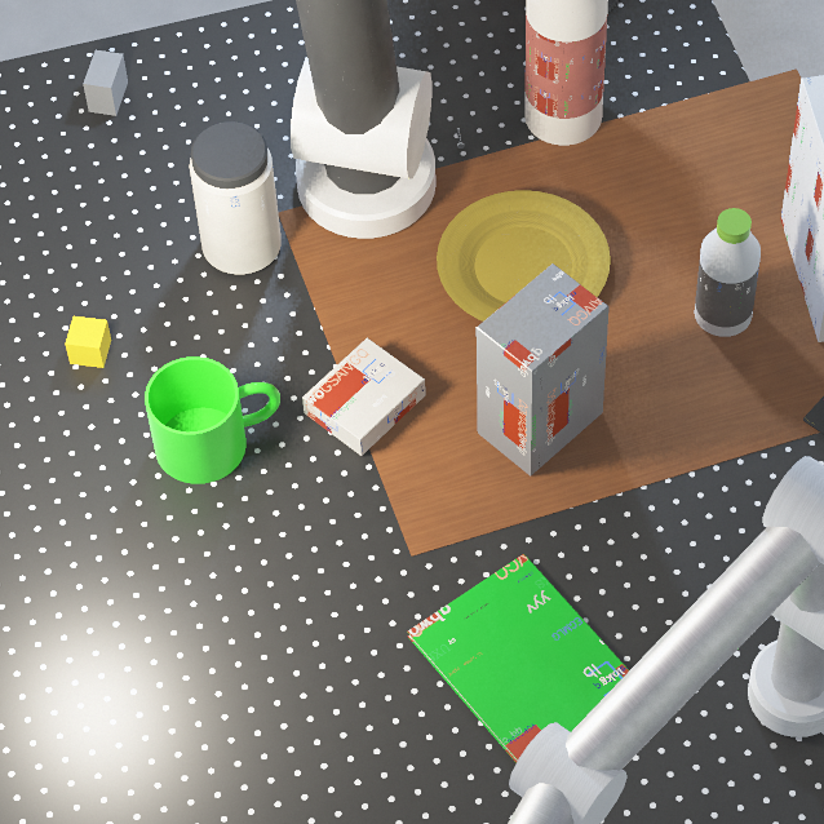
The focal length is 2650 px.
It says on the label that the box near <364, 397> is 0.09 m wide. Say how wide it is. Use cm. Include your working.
True size = 9.0 cm (your figure)
No estimate is needed, so the answer is 9.0 cm.
